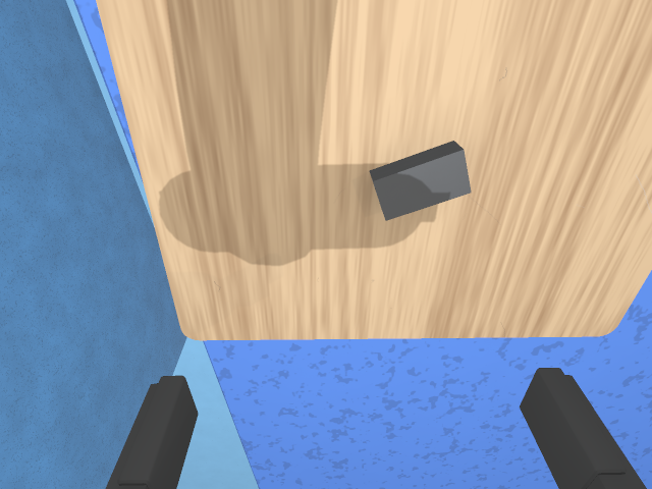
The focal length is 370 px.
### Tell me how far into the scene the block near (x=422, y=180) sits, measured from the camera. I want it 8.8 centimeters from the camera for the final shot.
Seen from the camera, the block near (x=422, y=180) lies at a depth of 21.9 centimeters.

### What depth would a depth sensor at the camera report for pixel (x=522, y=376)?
Along the camera's viewing axis, pixel (x=522, y=376) is 34.6 centimeters out.

